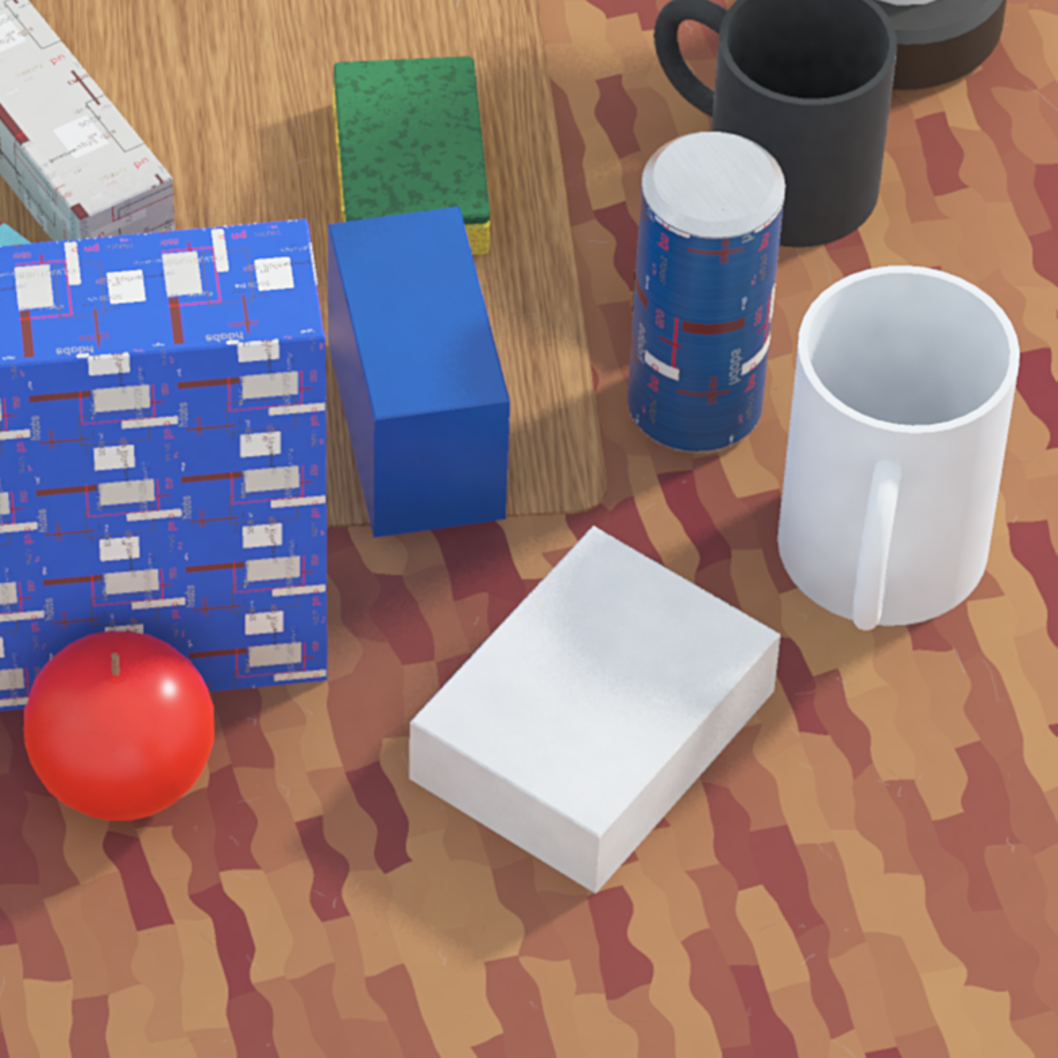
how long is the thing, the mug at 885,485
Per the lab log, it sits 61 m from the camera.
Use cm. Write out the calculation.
61 m can't be right, so I'll go by the picture.
Depth: about 185.2 cm
Edge pixels: (879, 624), (917, 267)
Span in pixels = sqrt((917 - 879)^2 + (624 - 267)^2) = 359 px
Focal length: about 4980 px
Actual span = depth * span in pixels / focal length = 185.2 * 359 / 4980 = 13.4 cm
